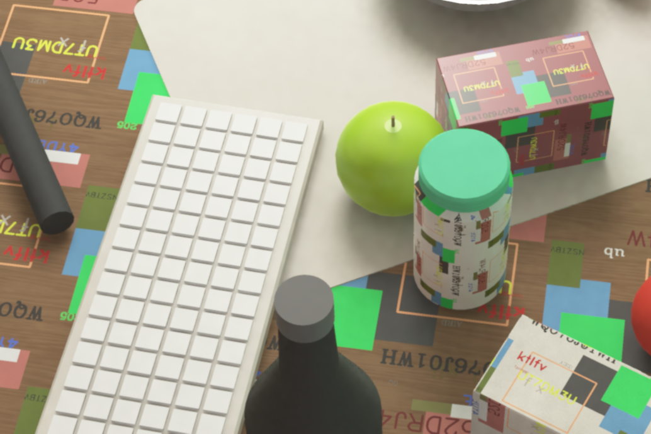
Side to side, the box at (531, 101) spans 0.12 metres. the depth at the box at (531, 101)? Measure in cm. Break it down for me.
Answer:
Physical span = 12.0 cm, as given
Opposite edges: (440, 124), (611, 92)
Apparent span = sqrt((611 - 440)**2 + (124 - 92)**2) = 174 px
Focal length ~ 1830 px
Depth = focal length * physical span / apparent span = 1830 * 12.0 / 174 = 126.2 cm
